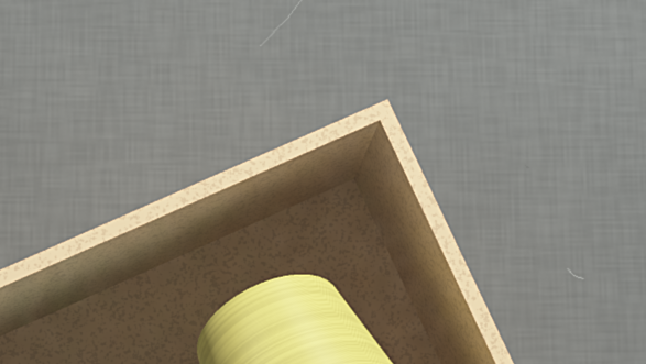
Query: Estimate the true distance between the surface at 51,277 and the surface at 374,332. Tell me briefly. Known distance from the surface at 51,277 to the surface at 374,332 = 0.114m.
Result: You said it's 0.114m.
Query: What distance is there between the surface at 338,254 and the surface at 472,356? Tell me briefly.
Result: It comes to 0.075m.
